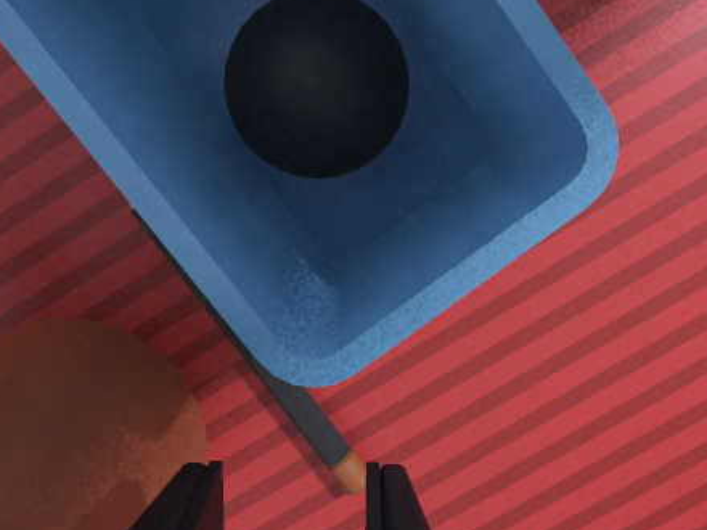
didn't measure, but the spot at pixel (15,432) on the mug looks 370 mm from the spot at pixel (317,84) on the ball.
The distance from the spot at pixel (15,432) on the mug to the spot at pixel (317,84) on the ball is 83 mm.
